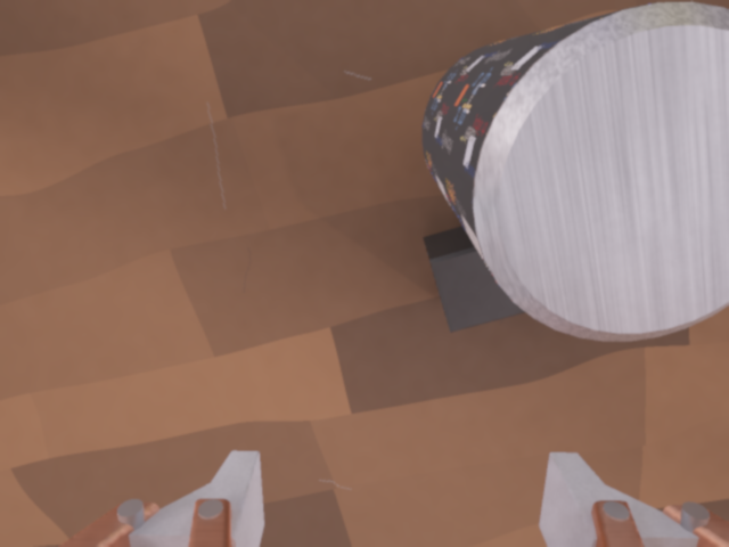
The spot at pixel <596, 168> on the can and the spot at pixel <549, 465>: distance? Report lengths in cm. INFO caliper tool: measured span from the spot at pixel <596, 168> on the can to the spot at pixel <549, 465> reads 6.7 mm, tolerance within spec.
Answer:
About 6.7 cm, going by the photo. Is 6.7 mm a typo?
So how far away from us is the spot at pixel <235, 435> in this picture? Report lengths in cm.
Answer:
26.8 cm
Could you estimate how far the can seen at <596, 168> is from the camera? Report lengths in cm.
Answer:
9.8 cm
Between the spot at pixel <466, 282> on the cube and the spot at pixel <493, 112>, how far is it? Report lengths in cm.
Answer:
10.7 cm
